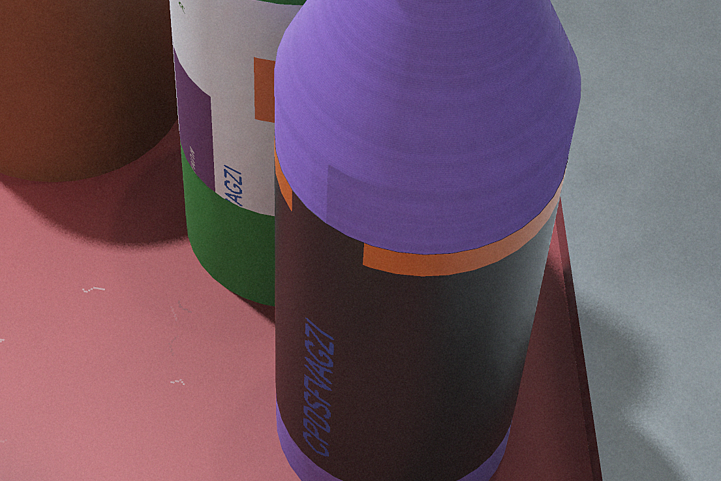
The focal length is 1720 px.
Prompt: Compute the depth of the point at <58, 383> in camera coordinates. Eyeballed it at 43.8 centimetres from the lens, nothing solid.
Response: 44.1 centimetres

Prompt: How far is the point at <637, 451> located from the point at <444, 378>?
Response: 7.7 centimetres

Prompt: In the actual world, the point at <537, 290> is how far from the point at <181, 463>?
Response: 11 centimetres

